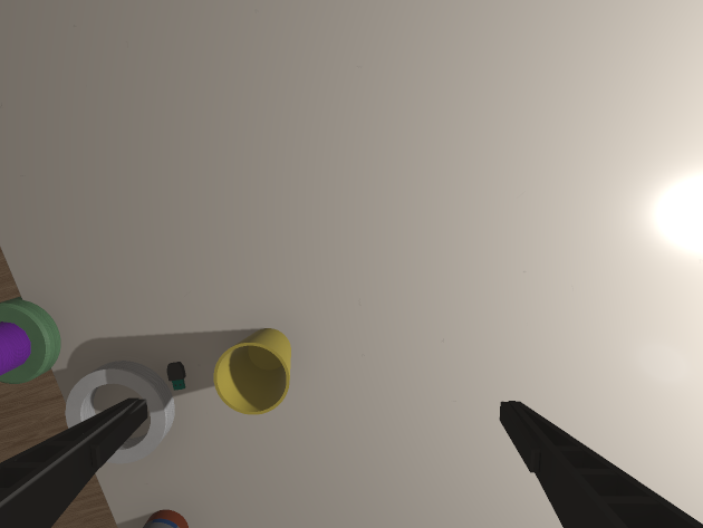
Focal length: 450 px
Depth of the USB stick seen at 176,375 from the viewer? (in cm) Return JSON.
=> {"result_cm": 48.9}
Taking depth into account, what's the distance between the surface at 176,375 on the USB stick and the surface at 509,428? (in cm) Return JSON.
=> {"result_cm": 45.8}
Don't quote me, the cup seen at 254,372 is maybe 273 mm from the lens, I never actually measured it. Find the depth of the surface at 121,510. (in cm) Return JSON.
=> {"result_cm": 52.6}
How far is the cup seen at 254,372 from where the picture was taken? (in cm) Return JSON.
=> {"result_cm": 48}
